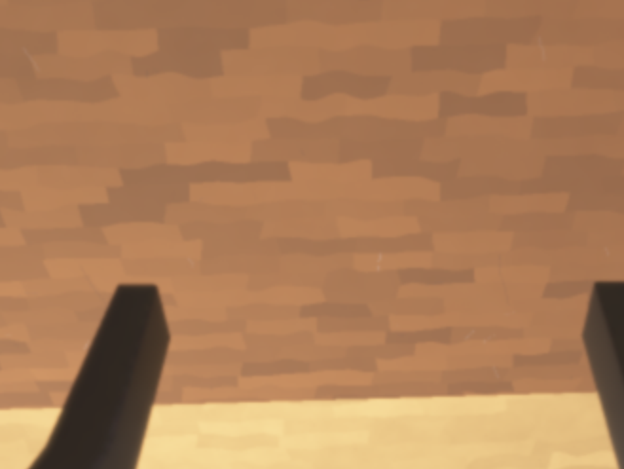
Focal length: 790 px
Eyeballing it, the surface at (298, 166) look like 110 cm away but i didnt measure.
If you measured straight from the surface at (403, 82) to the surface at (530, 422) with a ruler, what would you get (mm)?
1476 millimetres
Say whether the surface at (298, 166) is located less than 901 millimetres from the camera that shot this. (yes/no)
yes
